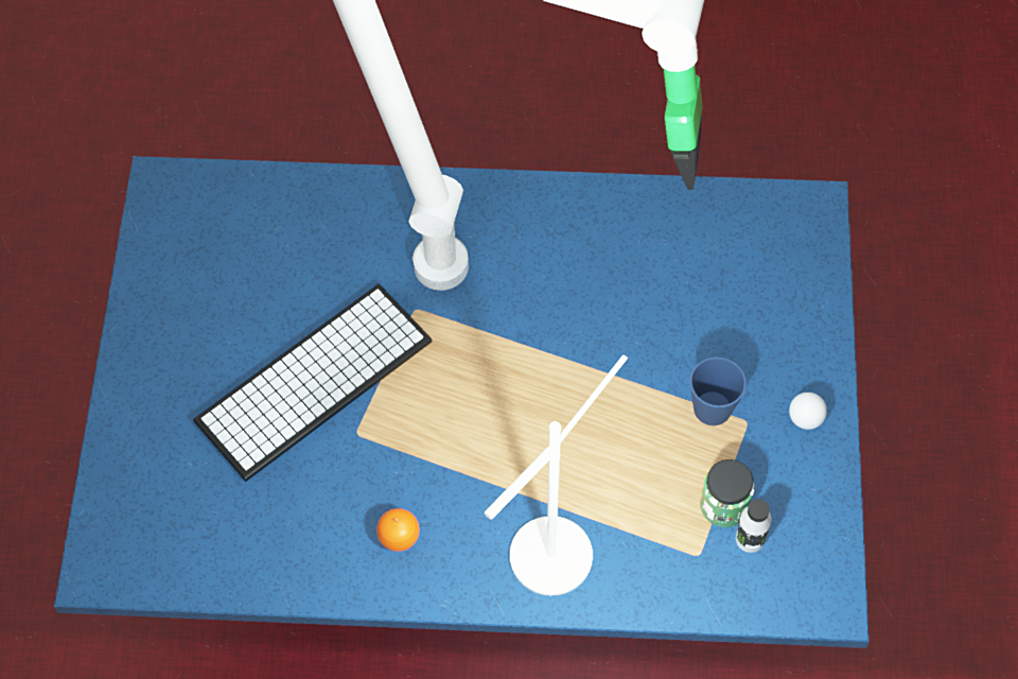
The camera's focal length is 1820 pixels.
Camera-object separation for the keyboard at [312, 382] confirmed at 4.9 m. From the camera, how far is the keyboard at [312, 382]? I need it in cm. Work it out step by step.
Distance = 490.0 cm (from the question)
So the depth is 490.0 cm.
